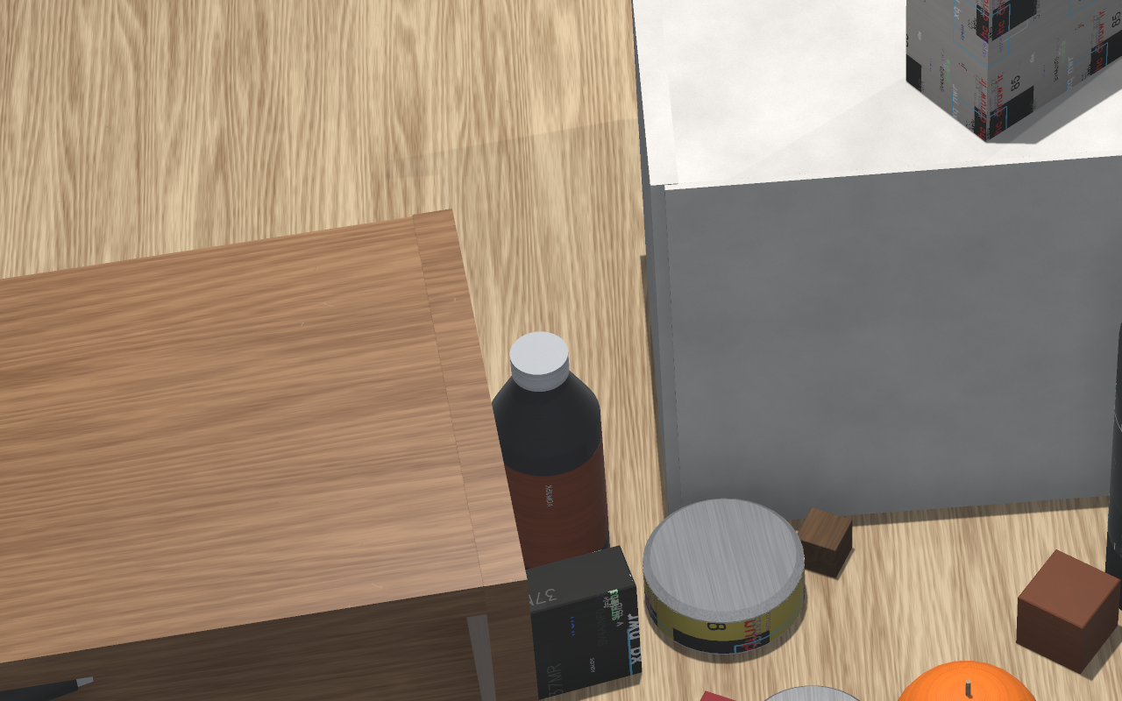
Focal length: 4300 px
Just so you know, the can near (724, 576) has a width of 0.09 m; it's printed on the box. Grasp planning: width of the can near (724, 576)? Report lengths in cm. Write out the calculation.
True span = 9.0 cm, as given
Answer: 9.0 cm
